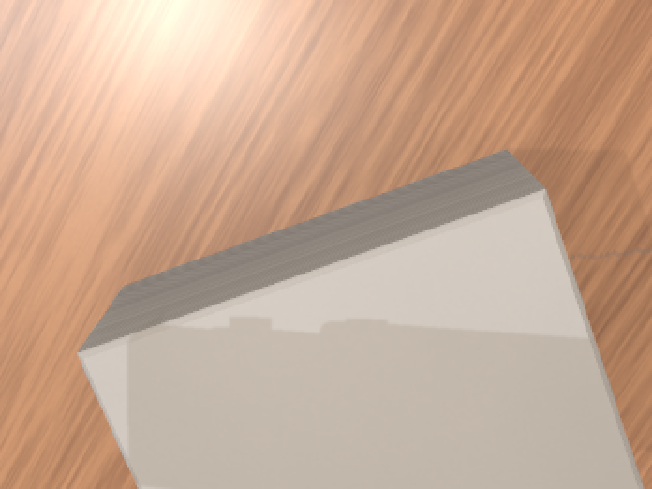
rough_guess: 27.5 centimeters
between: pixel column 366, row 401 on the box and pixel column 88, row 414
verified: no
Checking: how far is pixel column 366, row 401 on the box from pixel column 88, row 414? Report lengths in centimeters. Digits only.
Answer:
5.8
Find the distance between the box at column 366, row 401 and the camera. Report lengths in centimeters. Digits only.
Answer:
12.8
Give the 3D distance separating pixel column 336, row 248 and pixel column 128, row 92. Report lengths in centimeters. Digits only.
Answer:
4.4
